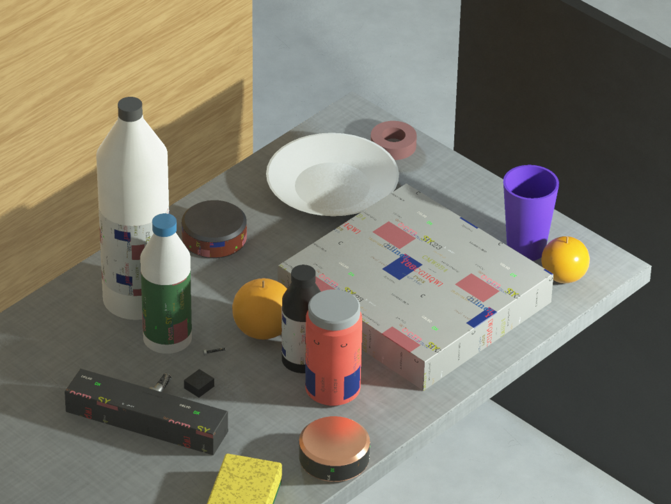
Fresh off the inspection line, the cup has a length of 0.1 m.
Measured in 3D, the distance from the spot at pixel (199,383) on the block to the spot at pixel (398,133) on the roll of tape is 0.5 m.
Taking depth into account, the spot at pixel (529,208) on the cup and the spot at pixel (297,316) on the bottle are 0.3 m apart.
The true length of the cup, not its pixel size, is 0.1 m.
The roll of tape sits 3.7 m from the camera.
